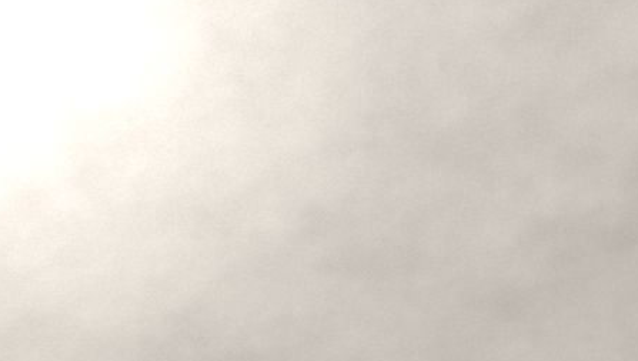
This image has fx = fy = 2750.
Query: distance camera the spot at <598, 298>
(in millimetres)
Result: 864 millimetres.
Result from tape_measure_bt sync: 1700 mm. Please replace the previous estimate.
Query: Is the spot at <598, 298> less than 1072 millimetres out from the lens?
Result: No.
